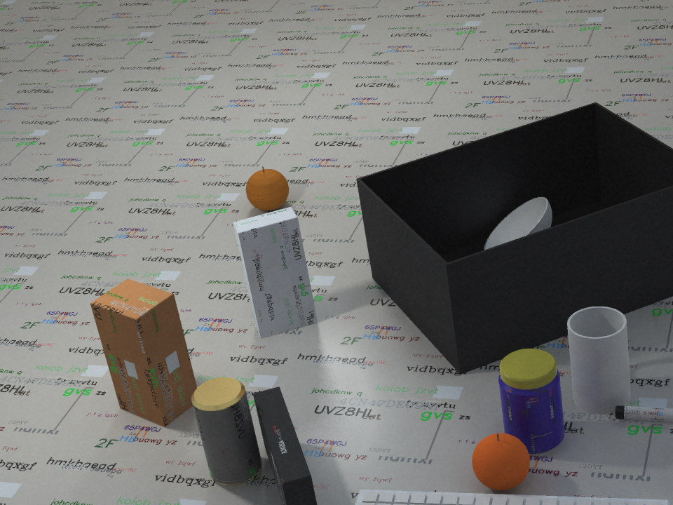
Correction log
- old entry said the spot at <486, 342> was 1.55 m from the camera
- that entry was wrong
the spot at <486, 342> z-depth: 1.8 m
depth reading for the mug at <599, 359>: 1.64 m
